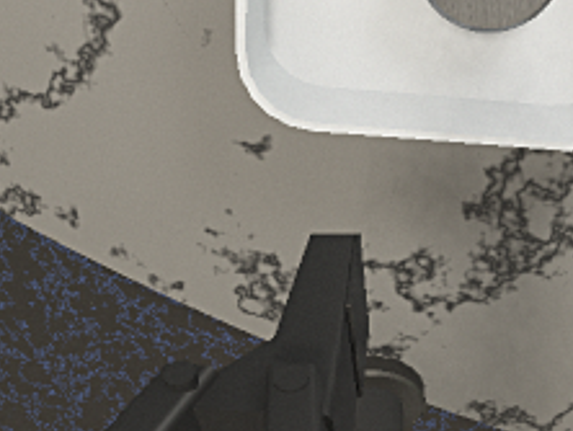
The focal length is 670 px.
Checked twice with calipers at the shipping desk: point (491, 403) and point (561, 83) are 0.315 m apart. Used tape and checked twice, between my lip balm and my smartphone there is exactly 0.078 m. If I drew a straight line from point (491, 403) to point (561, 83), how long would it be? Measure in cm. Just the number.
31.5
